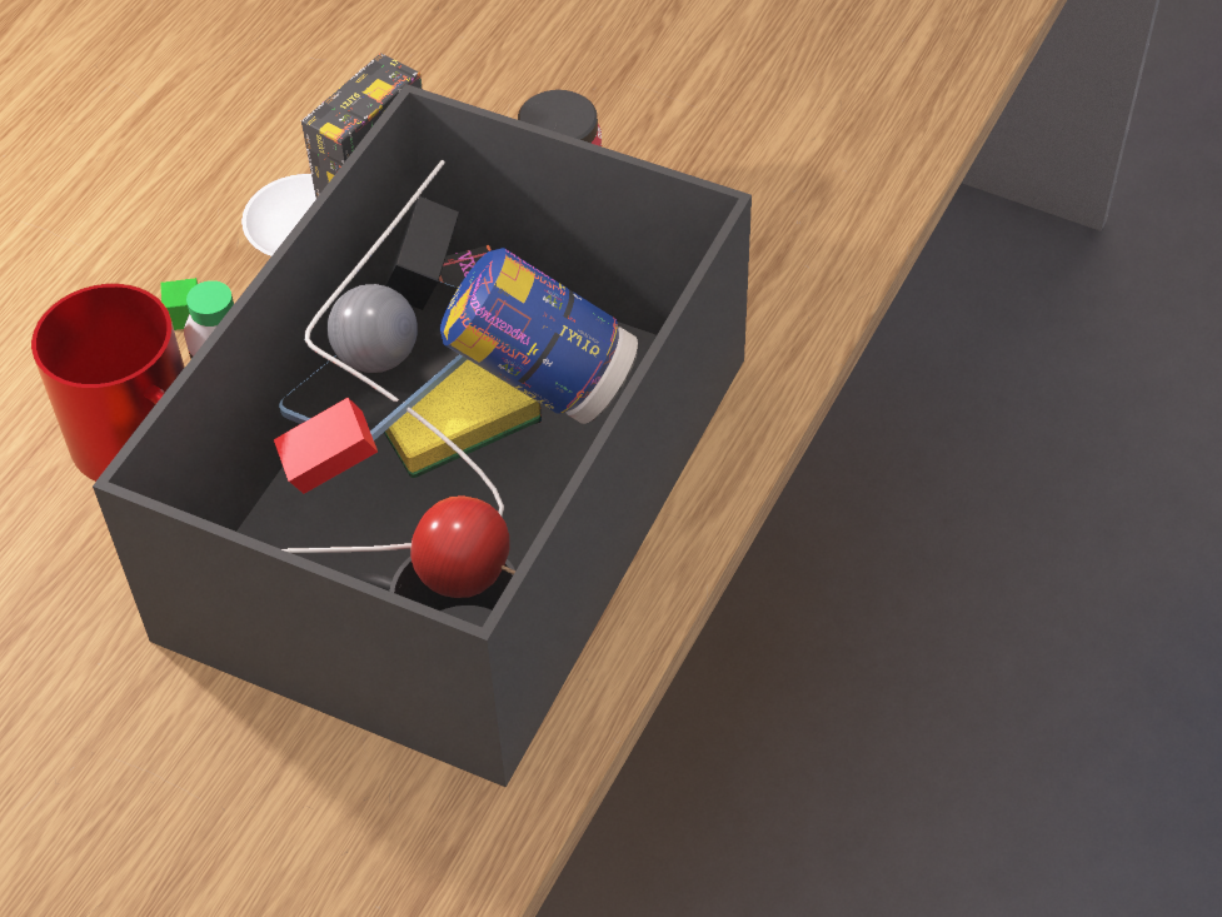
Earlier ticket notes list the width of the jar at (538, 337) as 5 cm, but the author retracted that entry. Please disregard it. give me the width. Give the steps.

Distance from the camera ≈ 129.3 cm
Edges: (510, 384), (569, 290)
Span in pixels = √((569 - 510)² + (384 - 290)²) = 111 px
Focal length ≈ 2050 px
Real span = distance from the camera · span in pixels / focal length = 129.3 · 111 / 2050 = 7.0 cm
